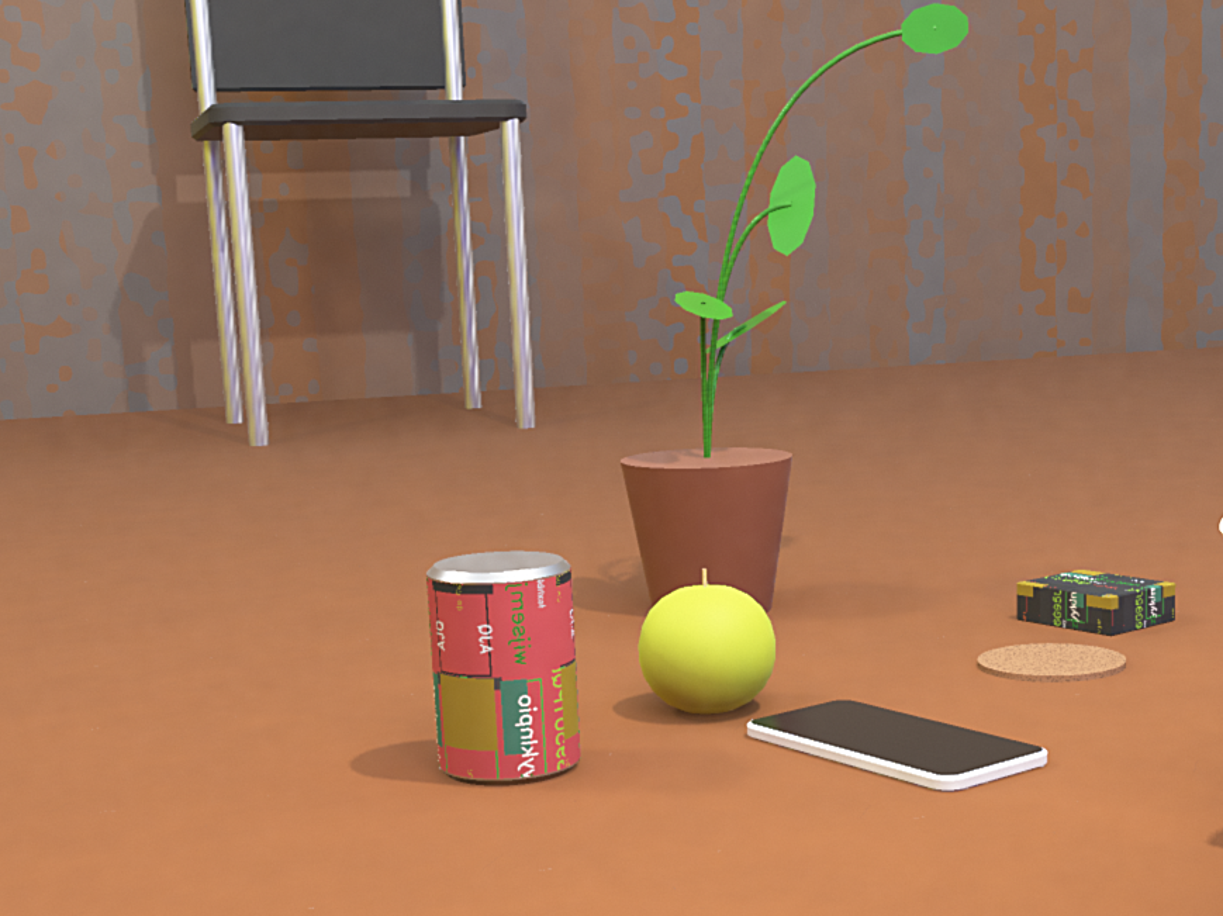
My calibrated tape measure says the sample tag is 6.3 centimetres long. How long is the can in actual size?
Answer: 12 centimetres
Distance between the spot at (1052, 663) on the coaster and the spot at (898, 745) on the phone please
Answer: 22.4 centimetres
